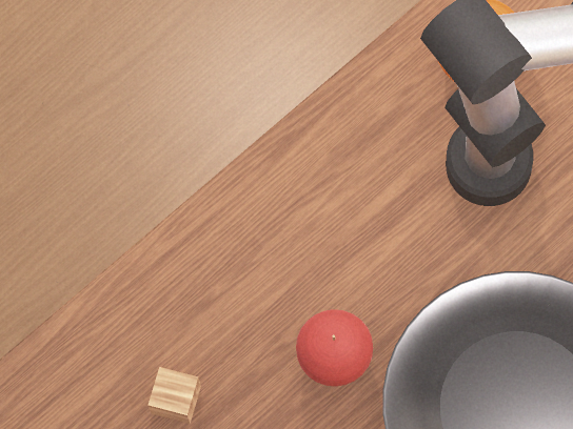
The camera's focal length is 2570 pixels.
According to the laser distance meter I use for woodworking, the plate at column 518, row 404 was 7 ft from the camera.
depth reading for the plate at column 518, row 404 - 7 ft.
